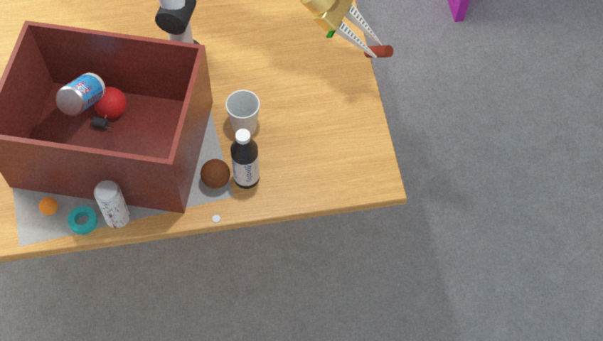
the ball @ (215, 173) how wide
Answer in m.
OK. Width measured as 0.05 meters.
0.05 meters.
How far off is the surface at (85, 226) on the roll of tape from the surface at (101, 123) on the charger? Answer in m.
0.2 meters.
